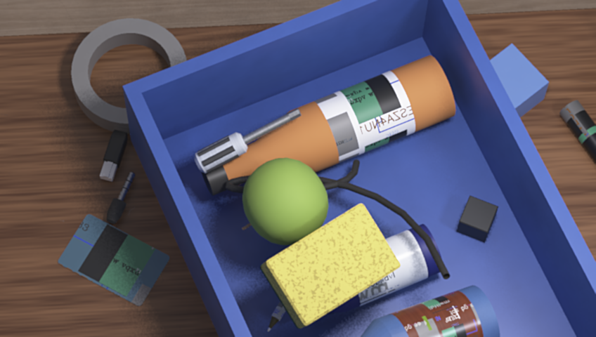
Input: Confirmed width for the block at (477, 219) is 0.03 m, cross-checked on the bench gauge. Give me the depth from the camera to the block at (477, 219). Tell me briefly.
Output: 2 m from the camera.
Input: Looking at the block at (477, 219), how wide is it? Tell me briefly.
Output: 0.03 m, going by the figure you gave.
